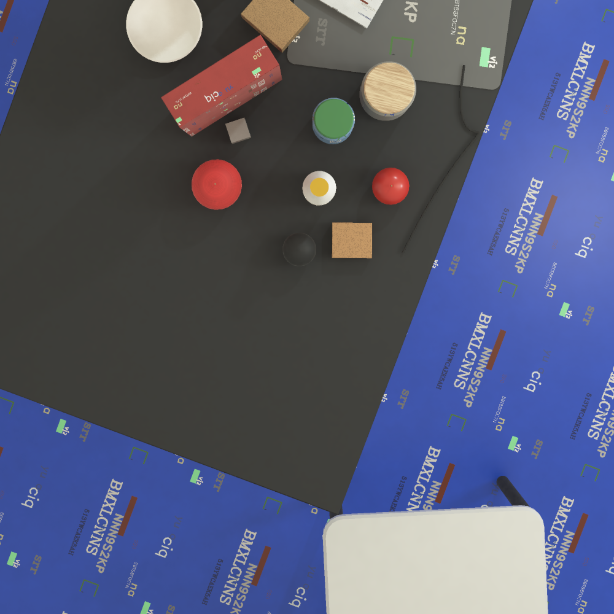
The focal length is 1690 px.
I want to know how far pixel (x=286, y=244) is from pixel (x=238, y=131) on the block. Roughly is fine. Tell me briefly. Roughly 0.2 metres.
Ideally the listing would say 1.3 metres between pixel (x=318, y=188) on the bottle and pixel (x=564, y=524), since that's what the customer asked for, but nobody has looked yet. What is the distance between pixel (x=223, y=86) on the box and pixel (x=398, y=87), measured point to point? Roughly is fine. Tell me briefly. Looks like 0.3 metres.
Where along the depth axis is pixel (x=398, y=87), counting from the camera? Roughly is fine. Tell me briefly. Maybe 2.7 metres.
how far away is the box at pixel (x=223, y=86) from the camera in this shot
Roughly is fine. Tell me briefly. It's about 2.6 metres away.
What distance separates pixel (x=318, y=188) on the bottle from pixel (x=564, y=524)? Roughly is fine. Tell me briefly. approx 1.4 metres
